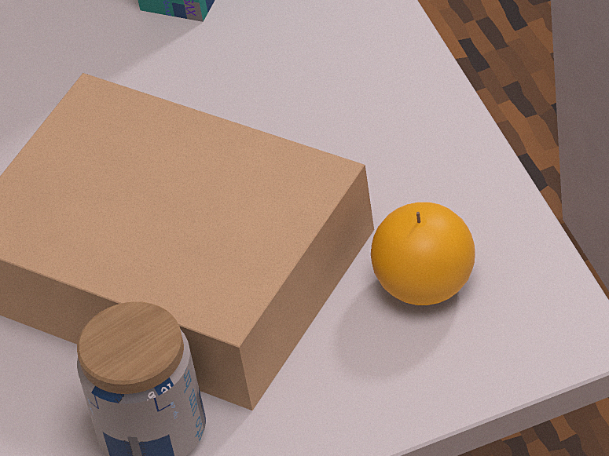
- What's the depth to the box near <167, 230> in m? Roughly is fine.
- 1.9 m
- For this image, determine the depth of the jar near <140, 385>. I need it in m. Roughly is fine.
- 1.8 m
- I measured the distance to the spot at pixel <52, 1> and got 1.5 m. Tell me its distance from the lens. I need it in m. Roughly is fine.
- 1.5 m
